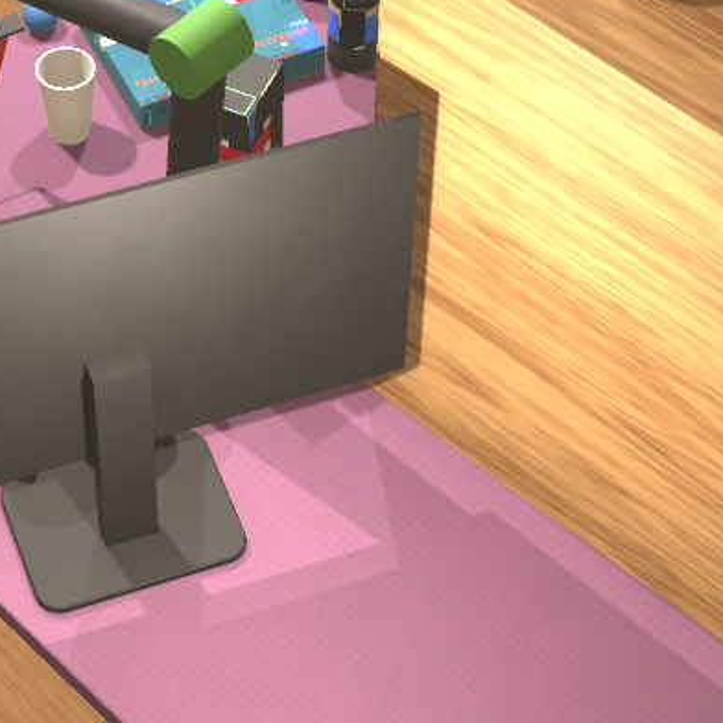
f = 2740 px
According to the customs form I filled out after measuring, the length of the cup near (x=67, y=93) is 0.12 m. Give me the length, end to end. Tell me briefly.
The overall length of the cup near (x=67, y=93) works out to 0.12 m.
